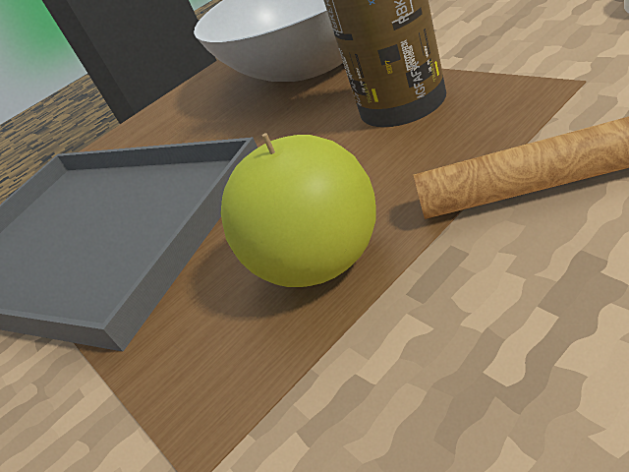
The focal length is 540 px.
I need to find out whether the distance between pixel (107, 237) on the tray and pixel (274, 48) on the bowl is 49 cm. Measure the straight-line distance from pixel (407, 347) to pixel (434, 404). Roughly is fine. ~3 cm.
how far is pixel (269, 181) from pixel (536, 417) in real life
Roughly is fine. ~15 cm.
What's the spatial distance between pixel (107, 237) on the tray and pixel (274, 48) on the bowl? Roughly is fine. ~20 cm.
